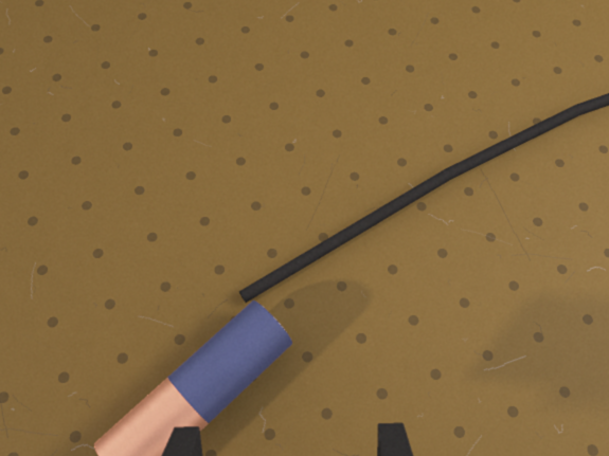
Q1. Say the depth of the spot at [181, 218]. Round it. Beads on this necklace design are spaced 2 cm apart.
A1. The spot at [181, 218] has a depth from the camera of 24 cm.

